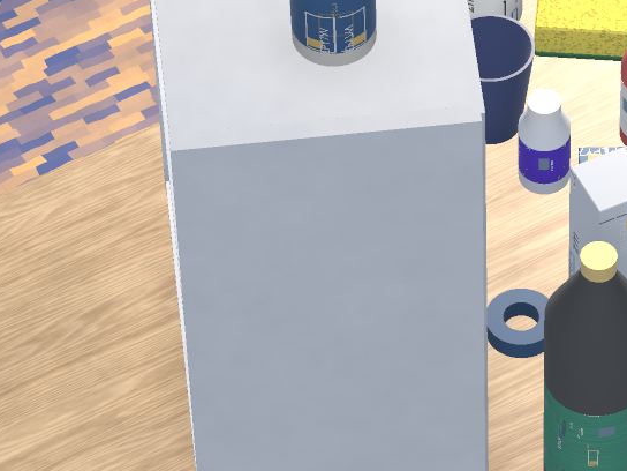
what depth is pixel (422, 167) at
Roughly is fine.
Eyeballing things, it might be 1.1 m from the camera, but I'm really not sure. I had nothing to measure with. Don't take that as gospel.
The distance between the lens and pixel (422, 167) is 4 m.
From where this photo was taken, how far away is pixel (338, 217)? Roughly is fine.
The z-distance from the camera to pixel (338, 217) is 4 m.
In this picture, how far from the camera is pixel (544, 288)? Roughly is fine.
Seen from the camera, pixel (544, 288) lies at a depth of 4.5 m.
